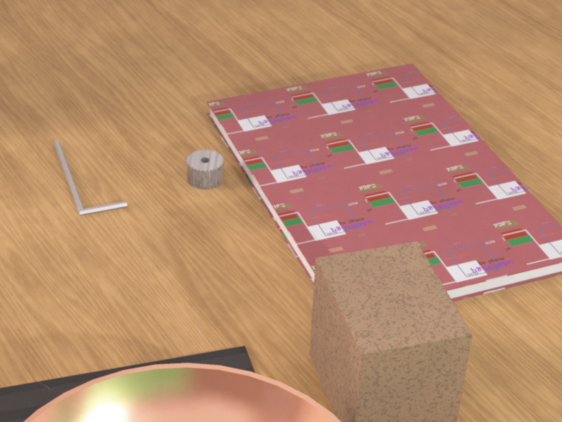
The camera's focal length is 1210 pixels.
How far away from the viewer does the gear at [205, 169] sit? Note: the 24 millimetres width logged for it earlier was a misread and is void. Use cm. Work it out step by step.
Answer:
Physical size ≈ 2.5 cm
Edge pixels: (186, 169), (224, 169)
Size in the image = 224 - 186 = 38 px
Depth = focal length * physical size / size in the image = 1210 * 2.5 / 38 = 79.6 cm
